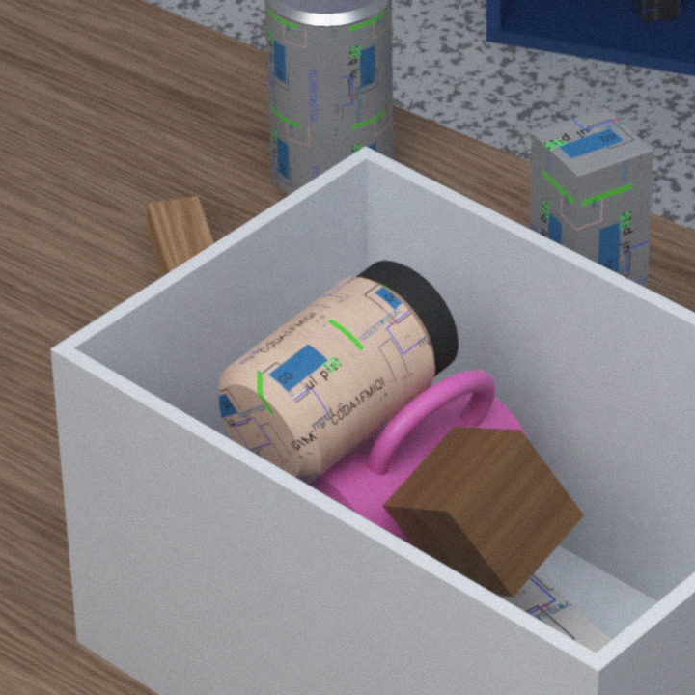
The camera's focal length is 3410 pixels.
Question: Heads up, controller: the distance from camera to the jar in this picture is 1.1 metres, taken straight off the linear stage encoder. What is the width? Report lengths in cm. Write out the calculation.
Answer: Distance ≈ 110.0 cm, as given
Edge pixels: (295, 315), (382, 425)
Size in pixels = √((382 − 295)² + (425 − 315)²) = 140 px
Real size = distance × size in pixels ÷ focal length = 110.0 × 140 ÷ 3410 = 4.5 cm
